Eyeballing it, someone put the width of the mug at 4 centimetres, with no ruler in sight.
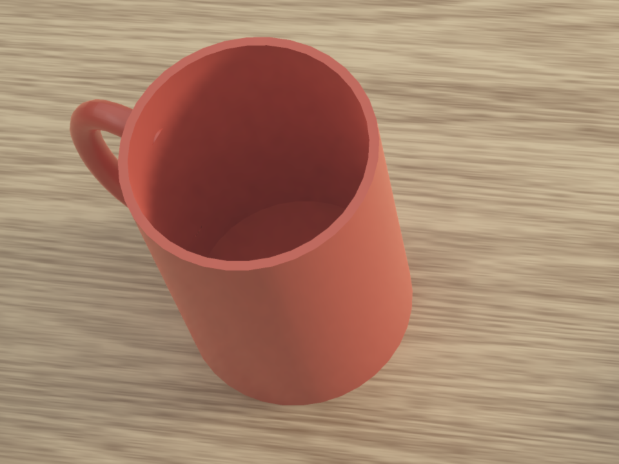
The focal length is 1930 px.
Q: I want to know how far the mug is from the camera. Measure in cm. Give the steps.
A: Physical size ≈ 8.2 cm
Opposite edges: (163, 279), (381, 146)
Size in the image = √((381 - 163)² + (279 - 146)²) = 255 px
Distance from the camera = focal length · physical size / size in the image = 1930 · 8.2 / 255 = 62.1 cm
